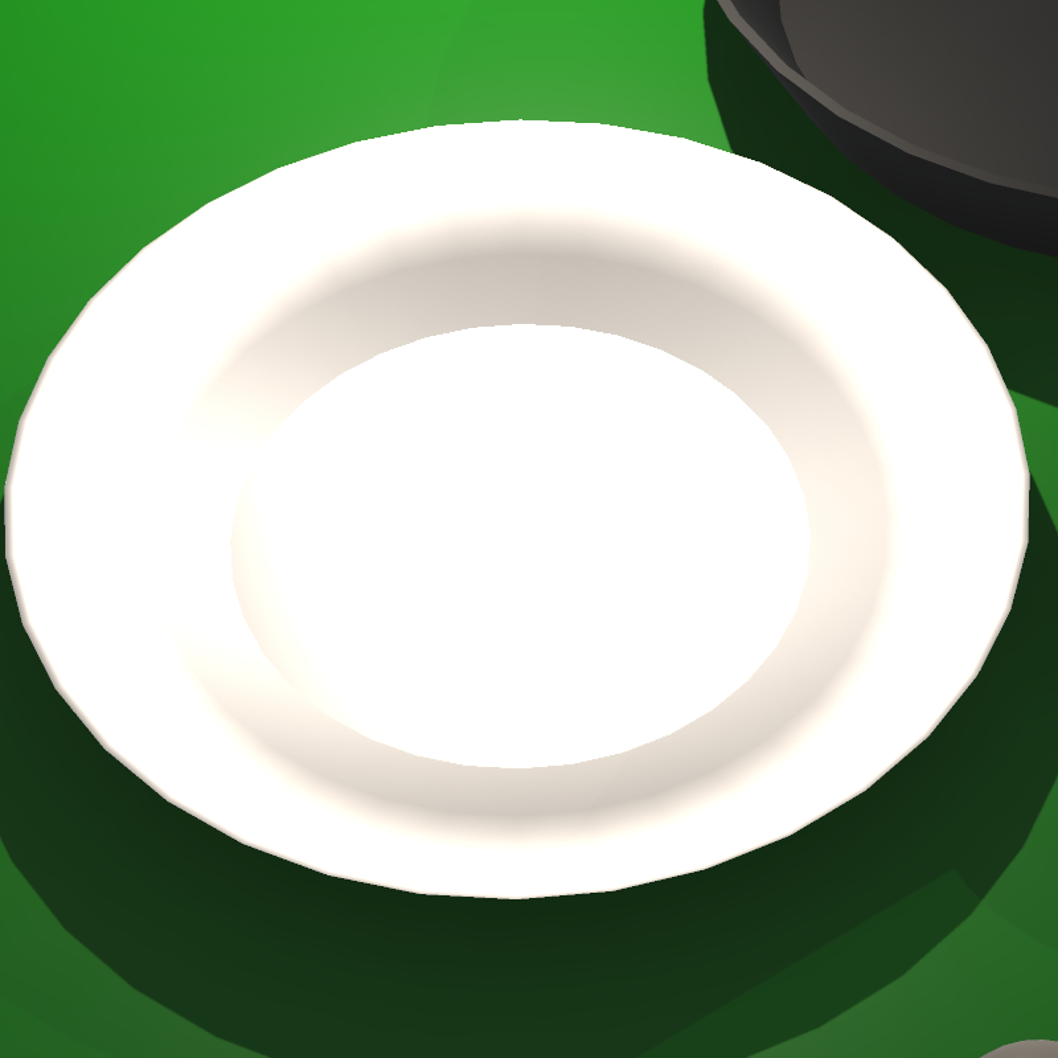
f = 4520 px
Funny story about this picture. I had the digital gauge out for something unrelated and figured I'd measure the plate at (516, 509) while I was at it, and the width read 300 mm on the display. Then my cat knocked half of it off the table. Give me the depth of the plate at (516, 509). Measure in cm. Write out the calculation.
Actual size ≈ 30.0 cm (your figure)
Endpoints: (5, 509), (1028, 509)
Apparent size = 1028 - 5 = 1023 px
Depth = focal length × actual size / apparent size = 4520 × 30.0 / 1023 = 132.6 cm
